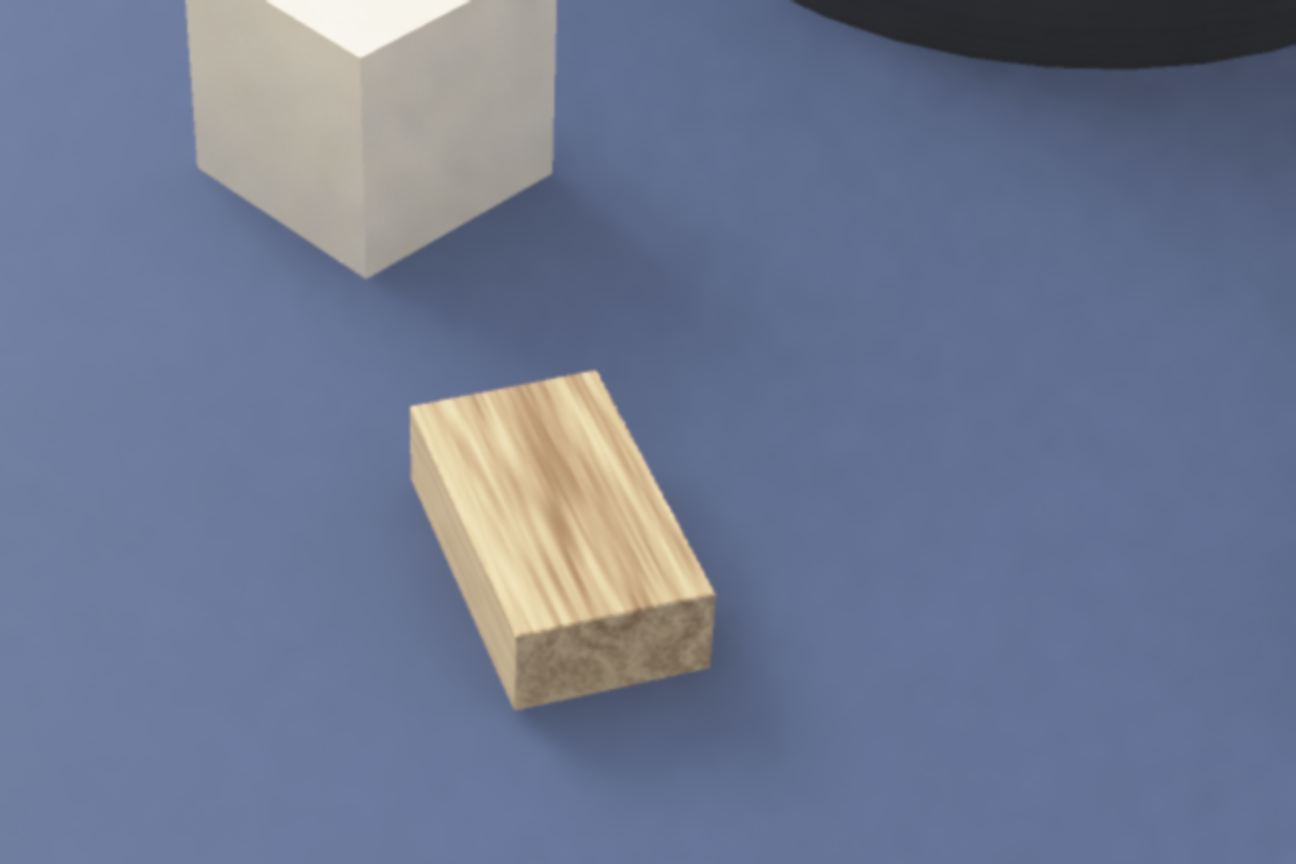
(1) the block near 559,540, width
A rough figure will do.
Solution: 4 centimeters wide.
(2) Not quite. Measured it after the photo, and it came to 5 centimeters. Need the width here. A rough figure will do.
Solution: It's 5 centimeters, as stated.
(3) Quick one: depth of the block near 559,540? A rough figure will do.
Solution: 70 centimeters from the camera.
